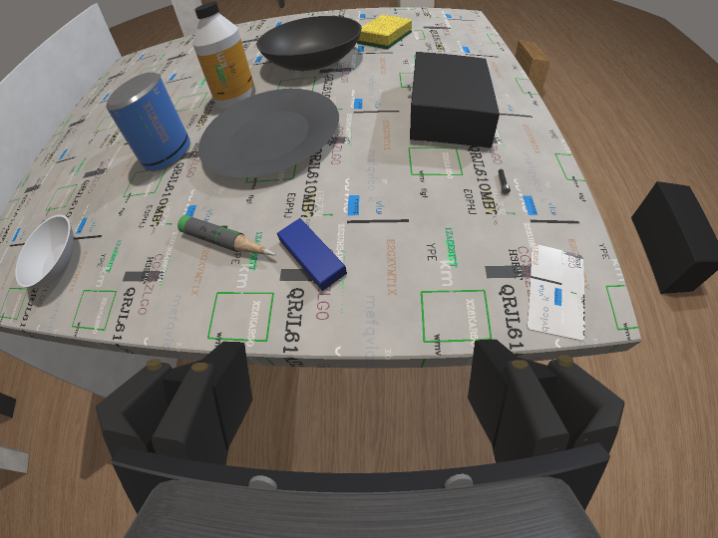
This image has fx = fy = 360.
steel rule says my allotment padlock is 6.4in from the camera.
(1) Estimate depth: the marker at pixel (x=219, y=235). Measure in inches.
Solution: about 12.3in
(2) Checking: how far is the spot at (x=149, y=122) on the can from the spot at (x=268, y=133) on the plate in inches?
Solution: about 5.8in
